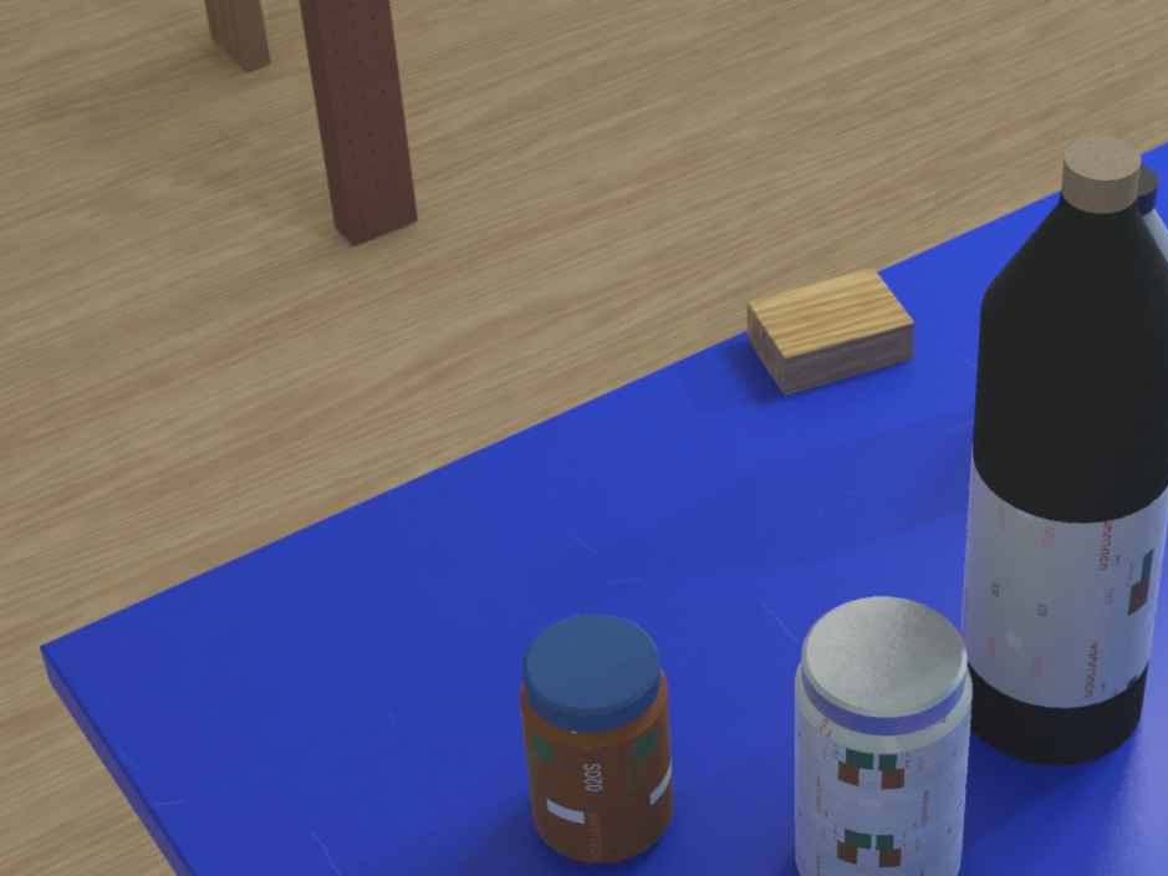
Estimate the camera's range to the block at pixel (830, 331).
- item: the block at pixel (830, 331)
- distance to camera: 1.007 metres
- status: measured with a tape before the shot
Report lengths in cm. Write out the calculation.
Distance ≈ 100.7 cm (your figure)
No estimate is needed, so the answer is 100.7 cm.
